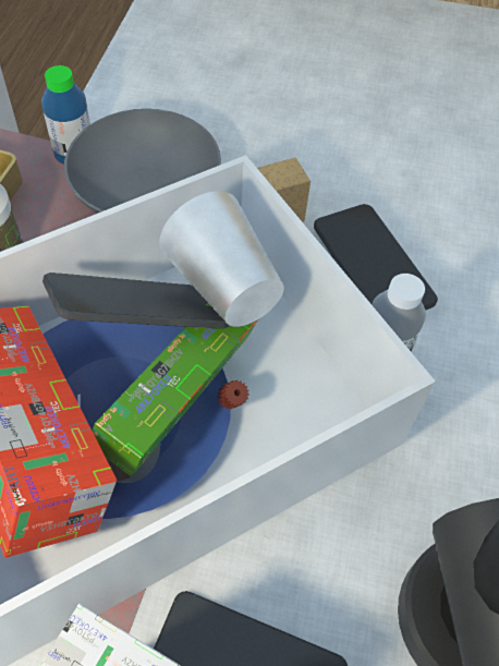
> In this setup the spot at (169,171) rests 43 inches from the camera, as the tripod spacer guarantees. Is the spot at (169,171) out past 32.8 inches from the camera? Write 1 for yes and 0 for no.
1
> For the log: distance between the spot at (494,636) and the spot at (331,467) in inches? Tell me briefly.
I get 9.4 inches.
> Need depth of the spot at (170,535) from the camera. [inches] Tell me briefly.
26.3 inches.
